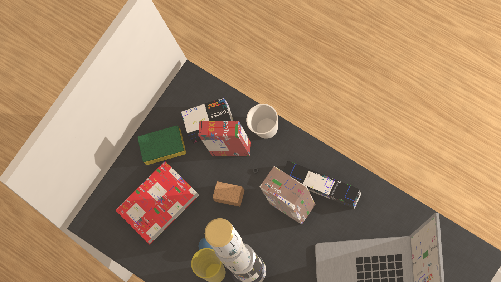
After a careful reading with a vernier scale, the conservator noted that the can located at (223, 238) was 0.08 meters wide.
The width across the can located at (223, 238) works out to 0.08 meters.
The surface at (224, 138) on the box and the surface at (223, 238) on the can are 0.49 meters apart.
